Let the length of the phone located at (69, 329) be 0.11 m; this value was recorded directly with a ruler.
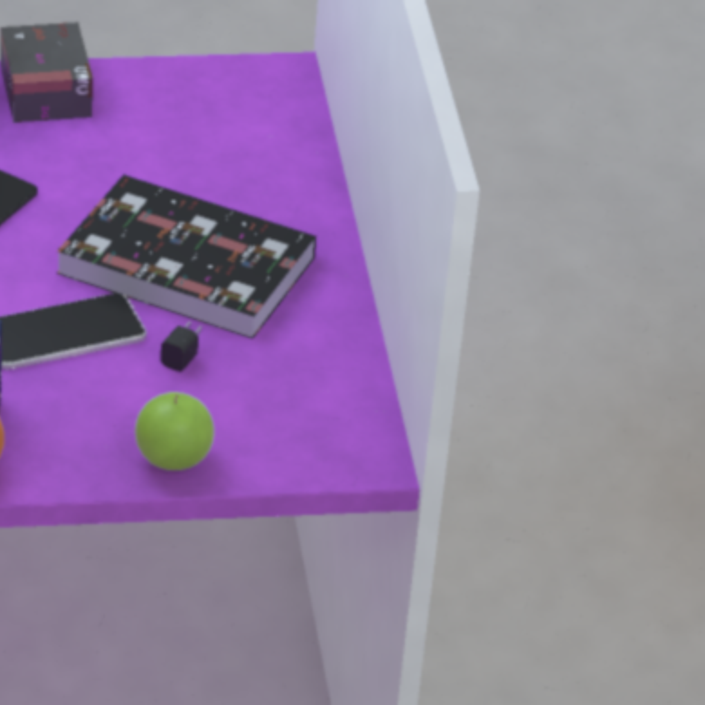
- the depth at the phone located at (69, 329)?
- approx. 2.55 m
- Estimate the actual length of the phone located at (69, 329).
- 0.11 m
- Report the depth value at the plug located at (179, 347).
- approx. 2.51 m
